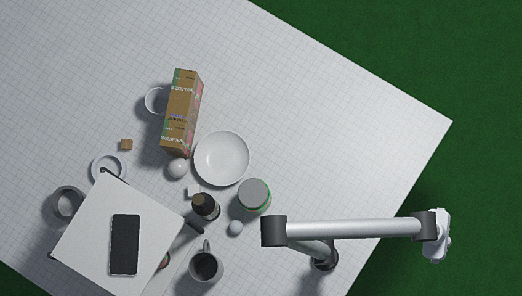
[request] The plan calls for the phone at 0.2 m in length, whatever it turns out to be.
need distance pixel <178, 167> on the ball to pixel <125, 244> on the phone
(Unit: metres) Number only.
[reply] 0.34
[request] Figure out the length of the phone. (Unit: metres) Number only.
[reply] 0.15
